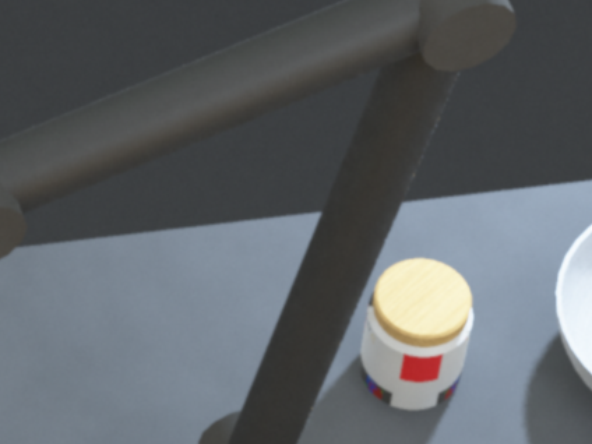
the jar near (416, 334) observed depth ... 2.2 meters.
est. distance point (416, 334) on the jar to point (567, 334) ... 0.11 meters.
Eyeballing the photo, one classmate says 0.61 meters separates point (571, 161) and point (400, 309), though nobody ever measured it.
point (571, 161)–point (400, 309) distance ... 1.36 meters.
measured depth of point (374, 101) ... 1.81 meters.
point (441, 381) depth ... 2.25 meters.
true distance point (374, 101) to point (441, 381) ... 0.48 meters.
